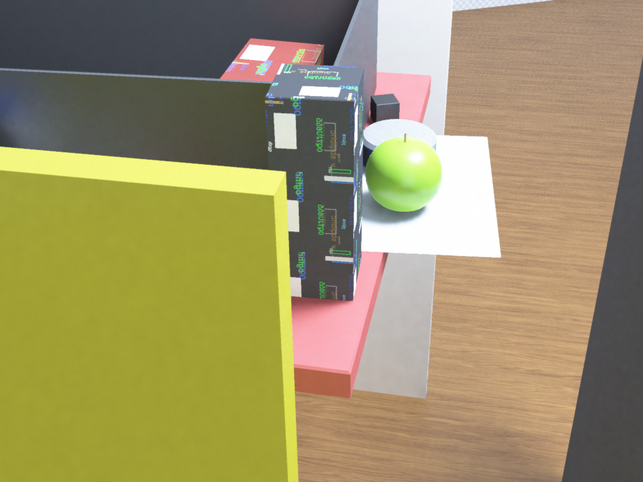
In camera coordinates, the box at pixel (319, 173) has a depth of 72.2 centimetres.
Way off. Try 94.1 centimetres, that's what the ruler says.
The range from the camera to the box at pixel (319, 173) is 94.1 centimetres.
